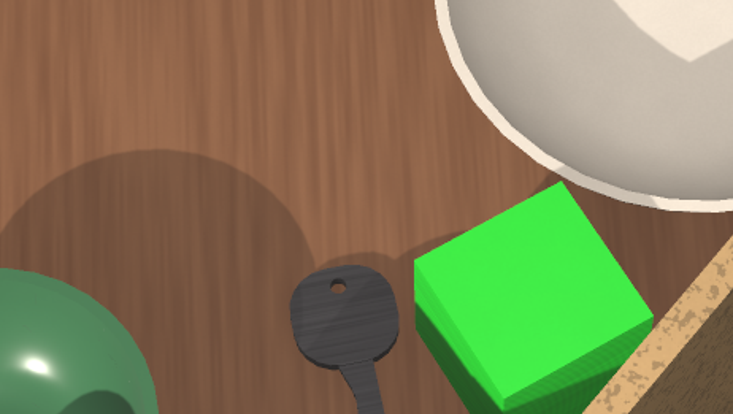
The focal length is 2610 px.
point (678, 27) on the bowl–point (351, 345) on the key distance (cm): 11.9
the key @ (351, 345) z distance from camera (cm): 62.4
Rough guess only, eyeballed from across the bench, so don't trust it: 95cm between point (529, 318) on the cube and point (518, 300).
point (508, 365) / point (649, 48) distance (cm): 11.3
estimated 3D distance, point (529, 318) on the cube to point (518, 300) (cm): 0.5
